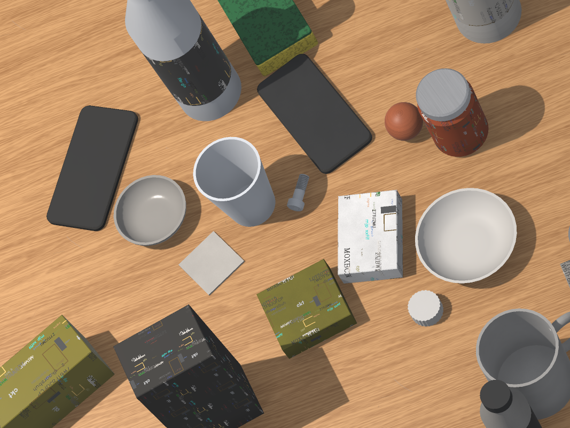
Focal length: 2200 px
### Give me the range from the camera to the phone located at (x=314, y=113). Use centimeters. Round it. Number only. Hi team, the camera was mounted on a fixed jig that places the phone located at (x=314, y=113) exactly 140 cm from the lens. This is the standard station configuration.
140

